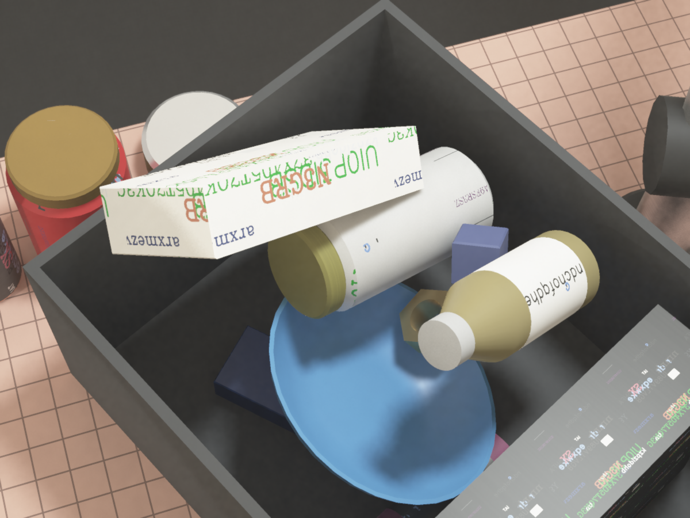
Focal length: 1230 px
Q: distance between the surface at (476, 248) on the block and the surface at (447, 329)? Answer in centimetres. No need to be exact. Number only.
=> 10
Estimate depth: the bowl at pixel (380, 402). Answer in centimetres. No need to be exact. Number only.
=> 82
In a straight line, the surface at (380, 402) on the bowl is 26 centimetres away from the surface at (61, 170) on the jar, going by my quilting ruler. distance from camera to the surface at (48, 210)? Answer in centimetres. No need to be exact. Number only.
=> 81
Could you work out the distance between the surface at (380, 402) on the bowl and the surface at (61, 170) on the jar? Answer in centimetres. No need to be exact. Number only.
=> 26
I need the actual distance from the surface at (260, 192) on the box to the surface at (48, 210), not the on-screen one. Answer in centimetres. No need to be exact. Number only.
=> 21
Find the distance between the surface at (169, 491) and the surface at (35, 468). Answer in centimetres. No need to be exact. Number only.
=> 9
